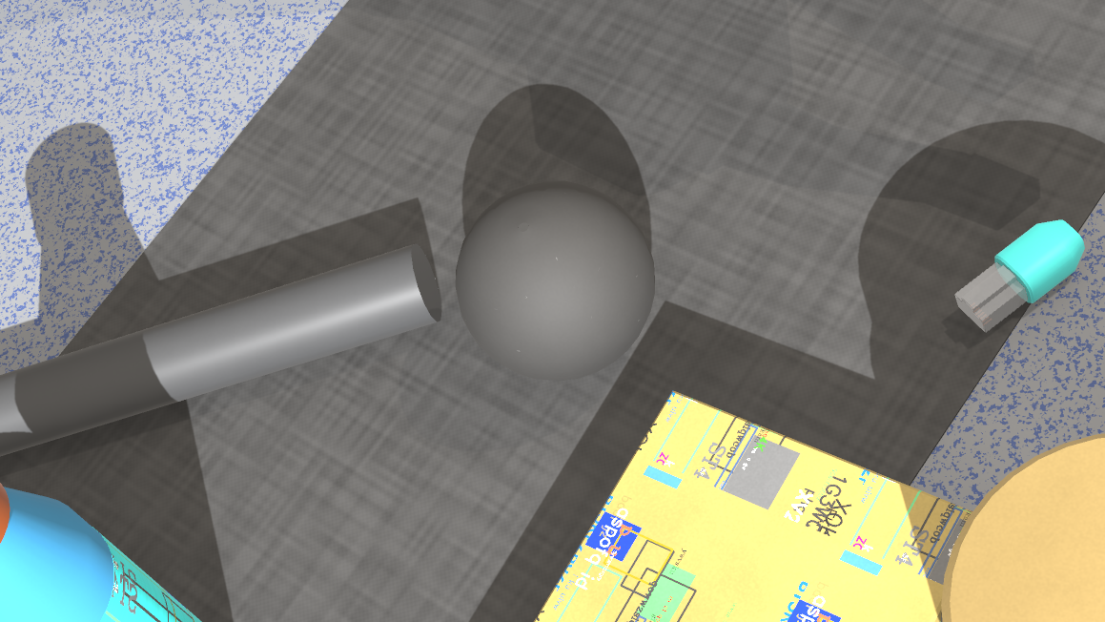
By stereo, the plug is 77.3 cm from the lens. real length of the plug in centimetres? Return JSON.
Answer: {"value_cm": 5.2}
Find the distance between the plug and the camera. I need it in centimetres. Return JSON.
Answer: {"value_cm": 77.3}
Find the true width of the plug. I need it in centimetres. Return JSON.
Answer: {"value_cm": 2.2}
